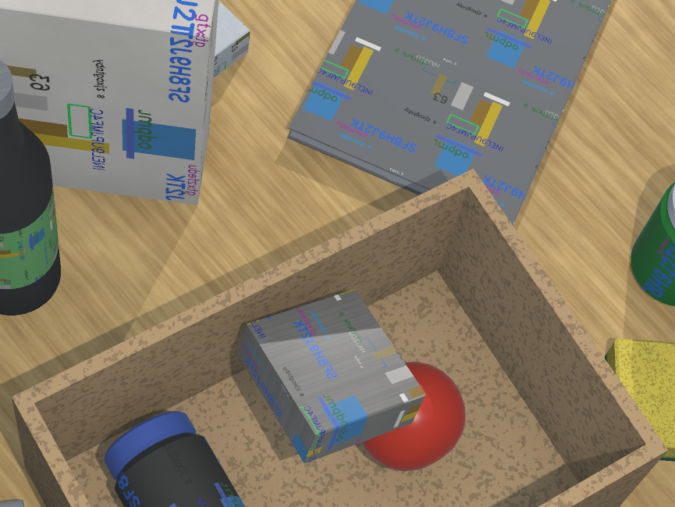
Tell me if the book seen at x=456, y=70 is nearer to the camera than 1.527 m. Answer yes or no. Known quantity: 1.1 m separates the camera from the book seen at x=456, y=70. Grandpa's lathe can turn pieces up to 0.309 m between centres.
Yes.
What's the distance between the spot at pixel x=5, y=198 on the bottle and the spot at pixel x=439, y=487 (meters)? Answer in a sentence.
The vector from the spot at pixel x=5, y=198 on the bottle to the spot at pixel x=439, y=487 has a length of 0.308 m.
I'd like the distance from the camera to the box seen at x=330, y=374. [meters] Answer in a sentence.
The camera is separated from the box seen at x=330, y=374 by 0.904 m.
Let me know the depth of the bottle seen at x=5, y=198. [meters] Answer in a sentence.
The camera sees the bottle seen at x=5, y=198 at a depth of 0.879 m.
